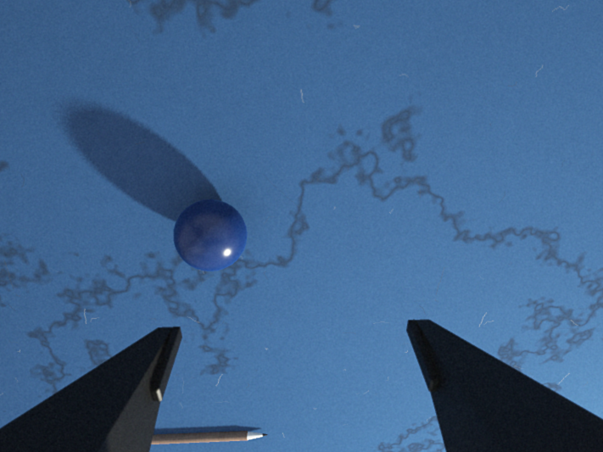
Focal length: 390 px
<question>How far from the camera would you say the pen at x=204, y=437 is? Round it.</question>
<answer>It's 34 cm away.</answer>
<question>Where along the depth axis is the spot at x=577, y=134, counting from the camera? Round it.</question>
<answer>It's about 24 cm away.</answer>
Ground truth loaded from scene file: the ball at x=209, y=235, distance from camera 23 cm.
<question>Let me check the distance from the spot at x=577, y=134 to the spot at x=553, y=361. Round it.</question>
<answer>I get 22 cm.</answer>
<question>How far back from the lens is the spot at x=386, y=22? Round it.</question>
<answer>The depth is 22 cm.</answer>
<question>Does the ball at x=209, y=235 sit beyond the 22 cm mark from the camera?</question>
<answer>Yes</answer>
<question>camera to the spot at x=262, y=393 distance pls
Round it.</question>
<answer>The camera is 36 cm from the spot at x=262, y=393.</answer>
